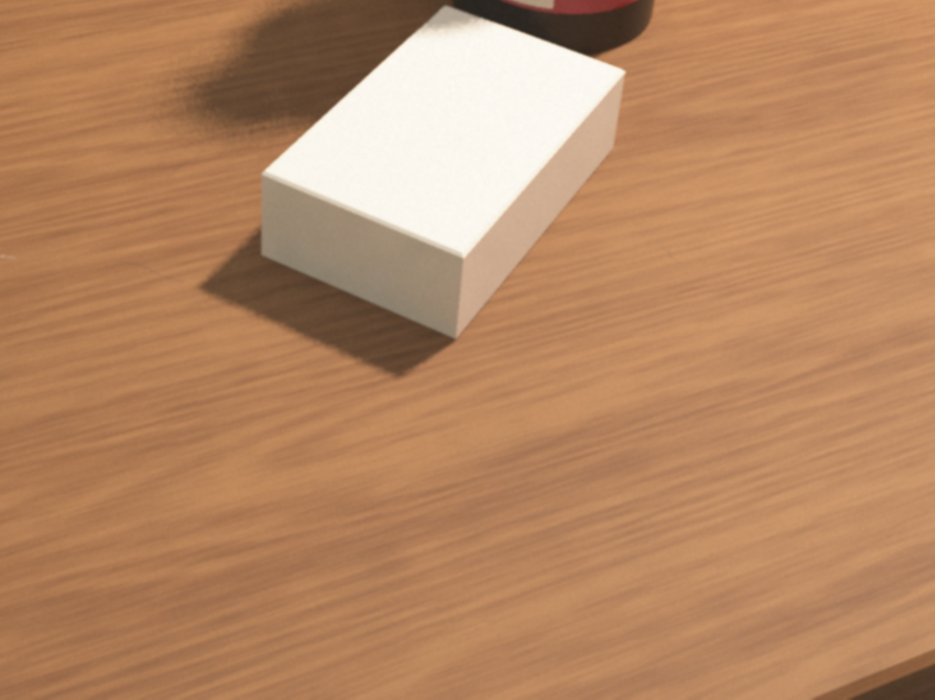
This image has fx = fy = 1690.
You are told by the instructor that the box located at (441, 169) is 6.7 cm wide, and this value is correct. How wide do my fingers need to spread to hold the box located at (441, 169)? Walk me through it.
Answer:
True size ≈ 6.7 cm (from the question)
No estimate is needed, so the answer is 6.7 cm.
